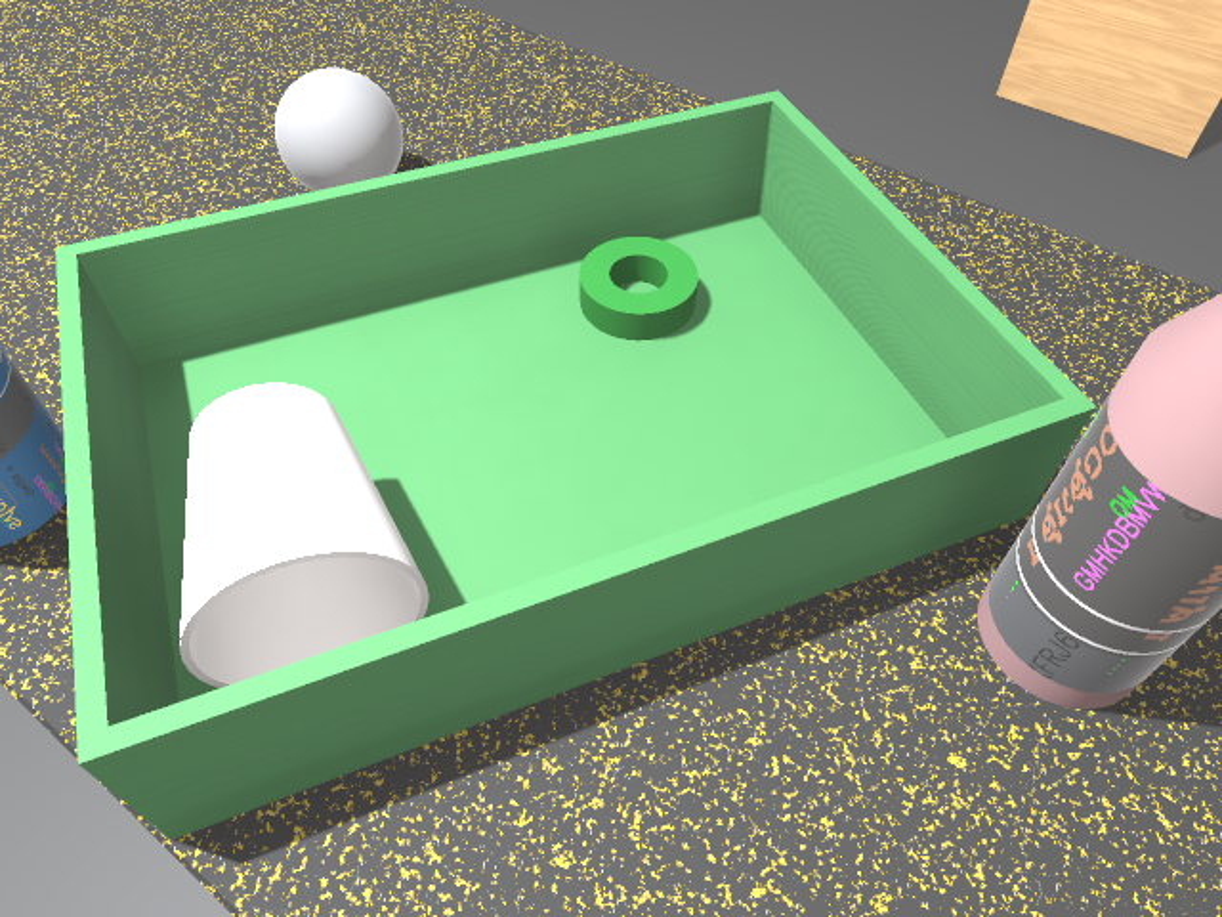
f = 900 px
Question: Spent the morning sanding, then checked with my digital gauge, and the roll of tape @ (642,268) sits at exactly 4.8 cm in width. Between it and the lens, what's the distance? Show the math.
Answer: Physical size ≈ 4.8 cm (from the question)
Edge pixels: (581, 288), (695, 288)
Apparent size = 695 − 581 = 114 px
Distance = focal length × physical size ÷ apparent size = 900 × 4.8 ÷ 114 = 37.9 cm
